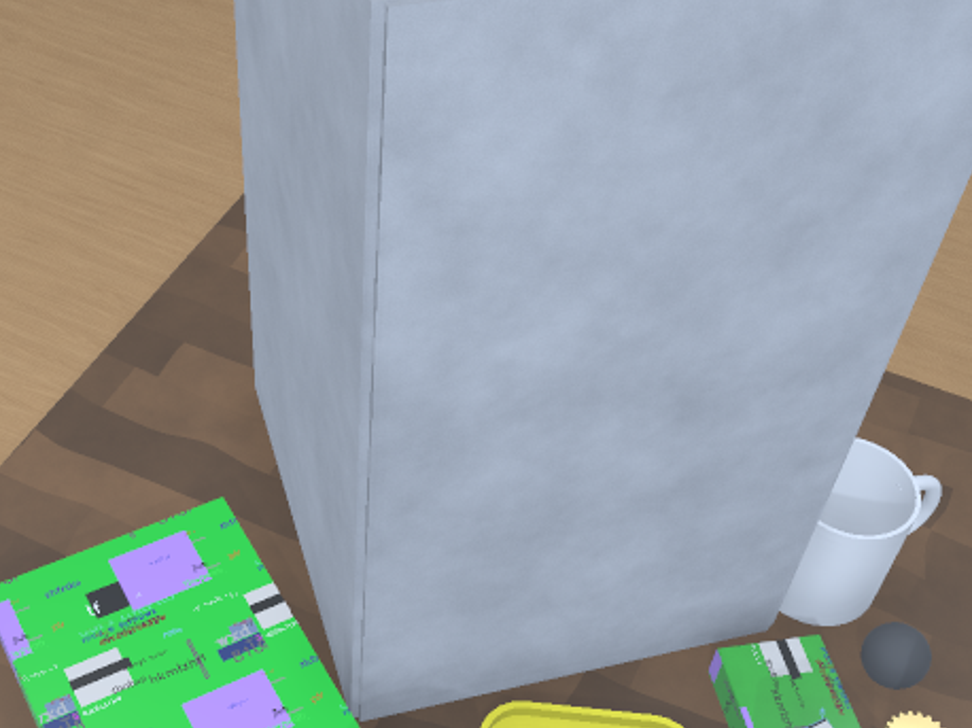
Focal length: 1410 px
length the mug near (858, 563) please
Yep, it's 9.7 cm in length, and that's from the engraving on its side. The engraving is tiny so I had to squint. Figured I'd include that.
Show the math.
True size = 9.7 cm (from the question)
So the length is 9.7 cm.
